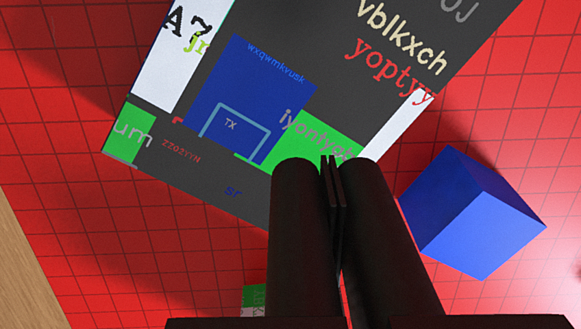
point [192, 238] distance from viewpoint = 11 inches
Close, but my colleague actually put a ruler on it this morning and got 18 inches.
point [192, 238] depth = 18 inches
